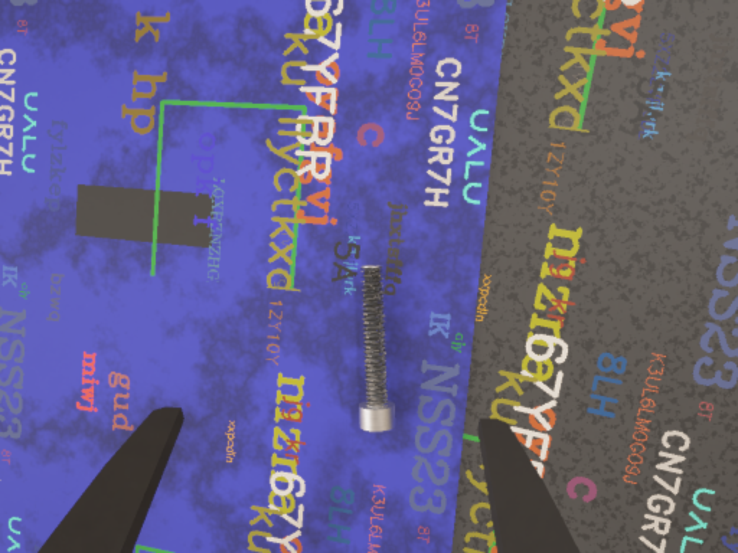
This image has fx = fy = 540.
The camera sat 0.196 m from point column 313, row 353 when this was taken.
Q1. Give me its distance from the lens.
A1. 0.196 m.

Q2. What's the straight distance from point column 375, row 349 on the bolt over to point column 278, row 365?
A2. 0.04 m.

